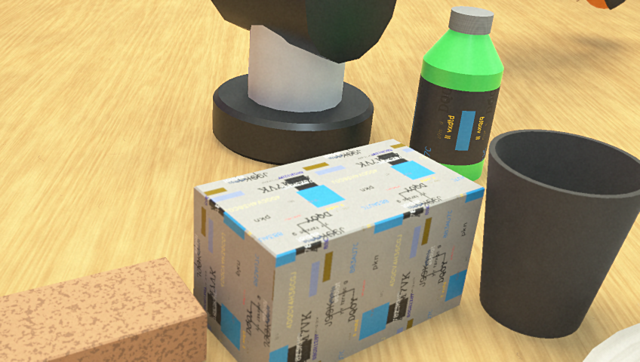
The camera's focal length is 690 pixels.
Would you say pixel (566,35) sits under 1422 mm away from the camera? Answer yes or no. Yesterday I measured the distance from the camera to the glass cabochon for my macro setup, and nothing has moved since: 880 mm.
yes

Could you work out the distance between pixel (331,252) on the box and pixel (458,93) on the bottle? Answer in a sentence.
It comes to 231 mm.

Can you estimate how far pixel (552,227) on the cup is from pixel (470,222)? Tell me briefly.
Looks like 43 mm.

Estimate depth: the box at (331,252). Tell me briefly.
Looks like 291 mm.

